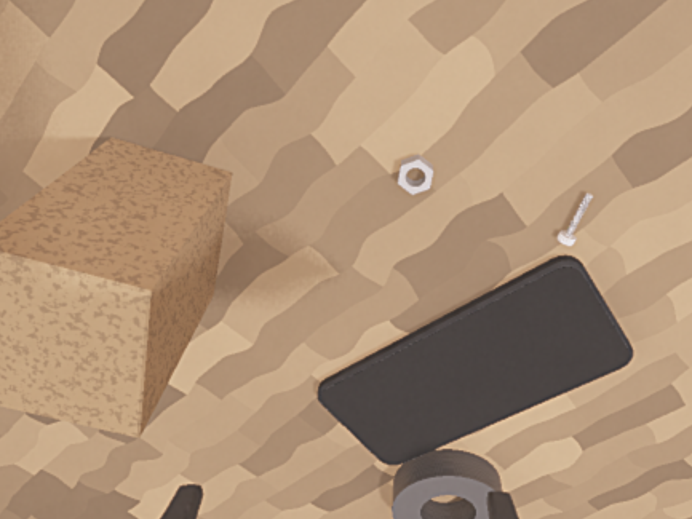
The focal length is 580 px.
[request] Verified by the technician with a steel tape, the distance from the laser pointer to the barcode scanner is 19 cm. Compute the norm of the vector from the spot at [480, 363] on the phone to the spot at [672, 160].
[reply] Around 12 cm, point to point.
